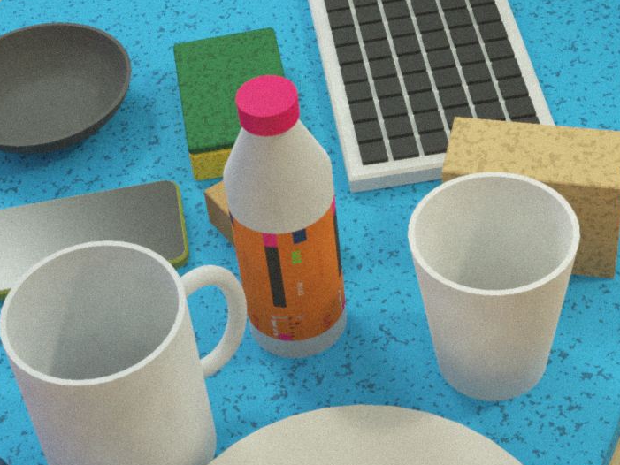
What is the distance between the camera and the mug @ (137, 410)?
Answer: ~68.7 cm
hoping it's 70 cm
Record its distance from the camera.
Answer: ~68.7 cm
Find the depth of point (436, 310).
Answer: ~73.6 cm
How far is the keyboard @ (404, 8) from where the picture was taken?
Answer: ~98.8 cm
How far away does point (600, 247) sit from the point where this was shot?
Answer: ~81.5 cm
